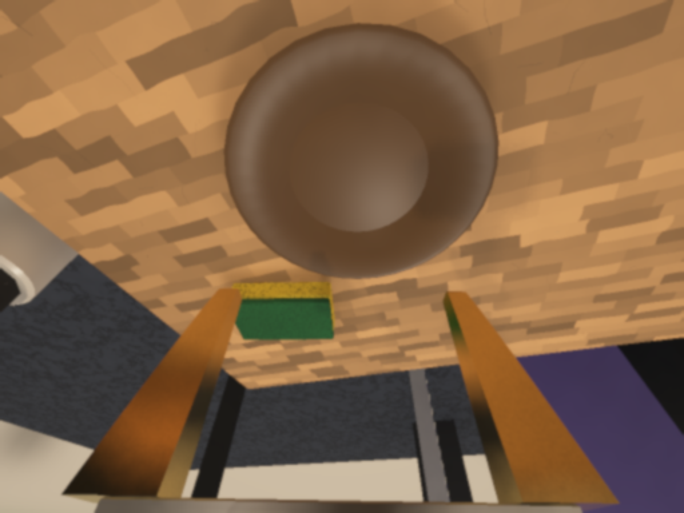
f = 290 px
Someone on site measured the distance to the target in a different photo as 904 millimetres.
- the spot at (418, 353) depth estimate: 336 millimetres
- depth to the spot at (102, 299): 1622 millimetres
